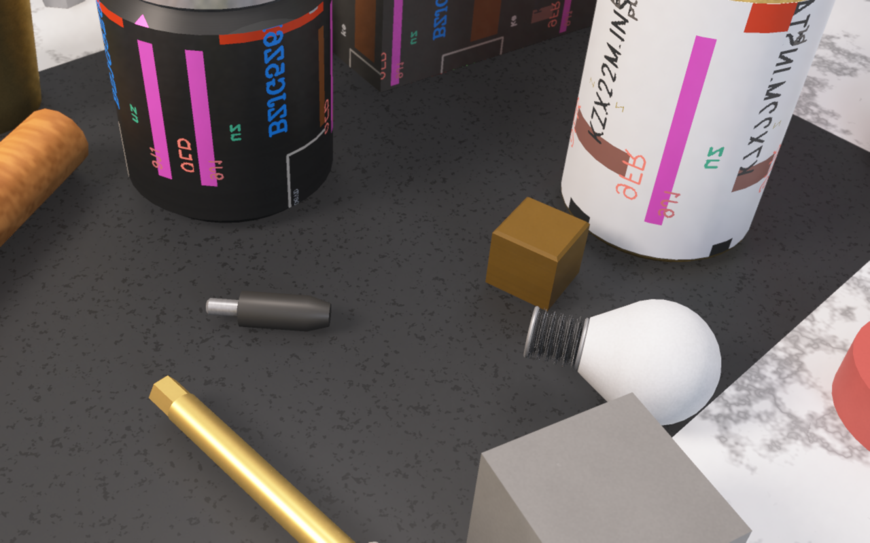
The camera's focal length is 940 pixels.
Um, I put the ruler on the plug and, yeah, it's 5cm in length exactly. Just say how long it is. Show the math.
Physical size = 5.0 cm (given)
No estimate is needed, so the answer is 5.0 cm.
